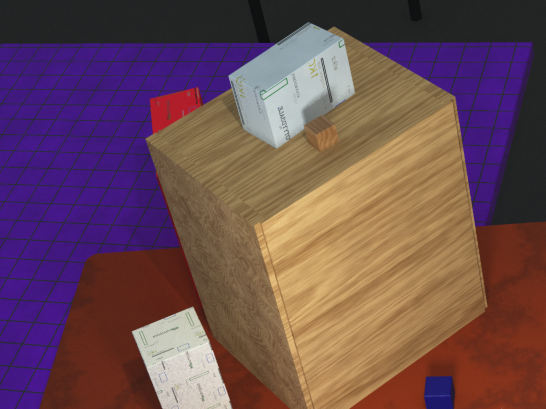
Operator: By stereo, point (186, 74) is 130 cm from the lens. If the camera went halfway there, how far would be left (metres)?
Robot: 0.65 meters
